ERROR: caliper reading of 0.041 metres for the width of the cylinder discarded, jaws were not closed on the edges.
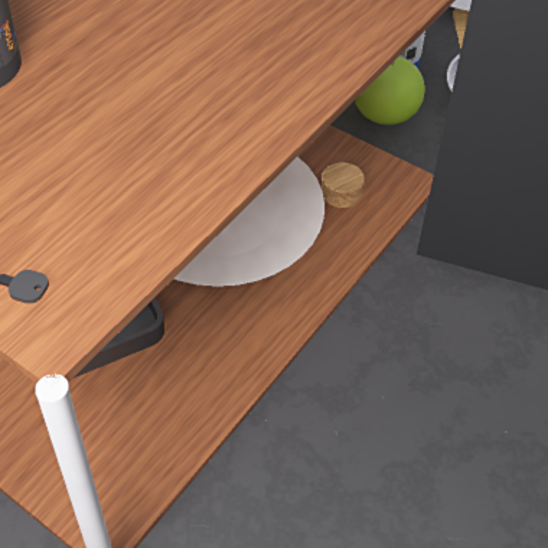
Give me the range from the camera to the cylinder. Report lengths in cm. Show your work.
True size ≈ 4.0 cm
Endpoints: (322, 185), (362, 185)
Apparent size = 362 - 322 = 40 px
Focal length ≈ 900 px
Distance = focal length × true size / apparent size = 900 × 4.0 / 40 = 90.0 cm
